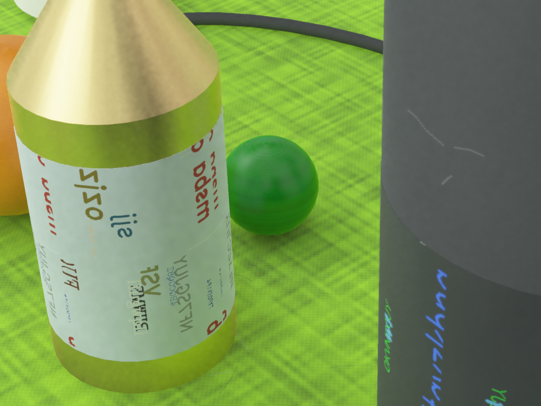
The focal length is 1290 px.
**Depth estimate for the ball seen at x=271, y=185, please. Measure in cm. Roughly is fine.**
49 centimeters

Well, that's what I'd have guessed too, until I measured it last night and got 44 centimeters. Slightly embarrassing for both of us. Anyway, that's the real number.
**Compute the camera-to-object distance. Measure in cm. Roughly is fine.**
44 centimeters

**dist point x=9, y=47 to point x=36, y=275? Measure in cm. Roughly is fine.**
8 centimeters

